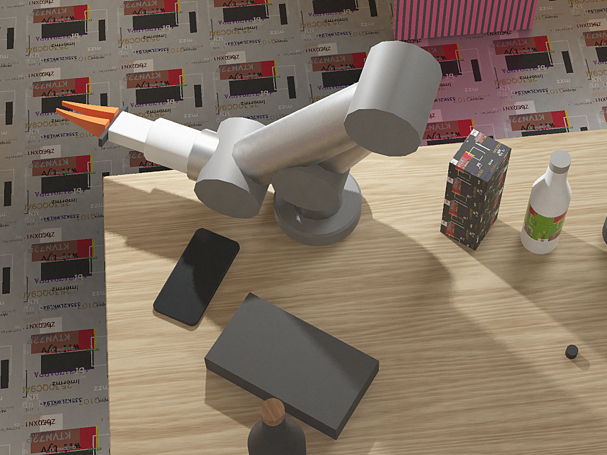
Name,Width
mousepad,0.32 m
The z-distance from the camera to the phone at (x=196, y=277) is 2.02 m.
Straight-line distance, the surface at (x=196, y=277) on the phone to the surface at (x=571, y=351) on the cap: 0.58 m.
